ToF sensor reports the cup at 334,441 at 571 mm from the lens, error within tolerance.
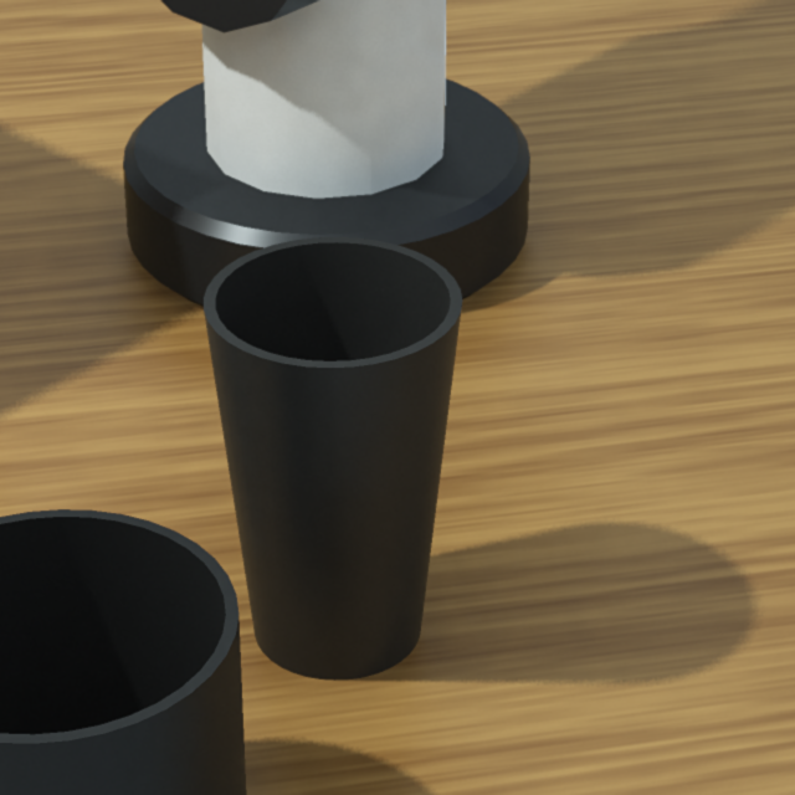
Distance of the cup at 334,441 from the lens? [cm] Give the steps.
Depth = 57.1 cm (given)
So the depth is 57.1 cm.
